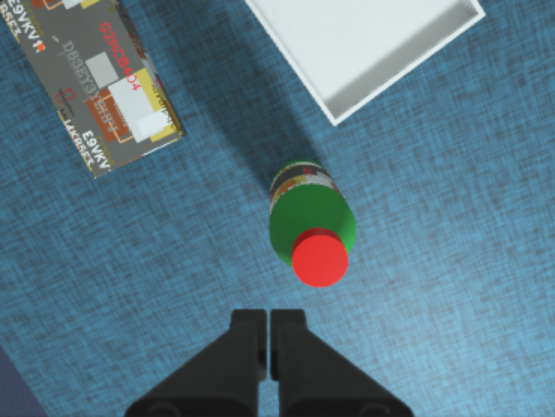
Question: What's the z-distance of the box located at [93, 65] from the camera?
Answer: roughly 13.1 in

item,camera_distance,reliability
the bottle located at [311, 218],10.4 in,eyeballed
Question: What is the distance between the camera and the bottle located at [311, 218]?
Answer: roughly 10.1 in

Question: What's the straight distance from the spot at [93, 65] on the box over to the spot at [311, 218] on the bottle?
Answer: roughly 8.4 in

